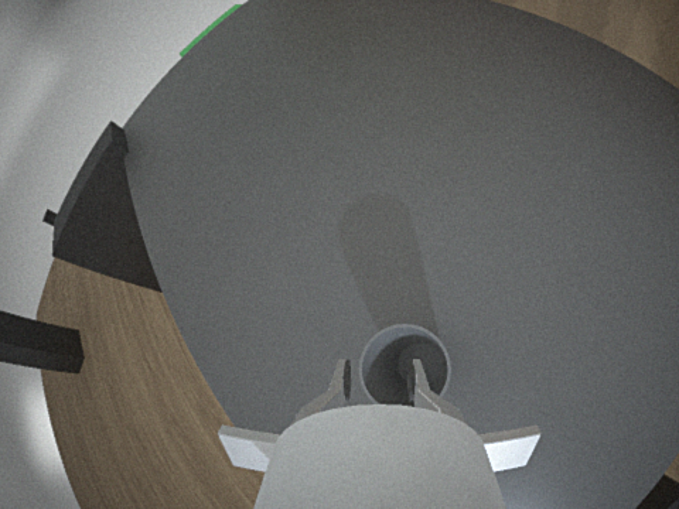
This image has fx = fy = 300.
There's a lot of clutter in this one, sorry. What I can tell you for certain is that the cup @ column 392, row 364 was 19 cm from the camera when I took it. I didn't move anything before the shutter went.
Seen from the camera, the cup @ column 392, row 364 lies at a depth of 19 cm.
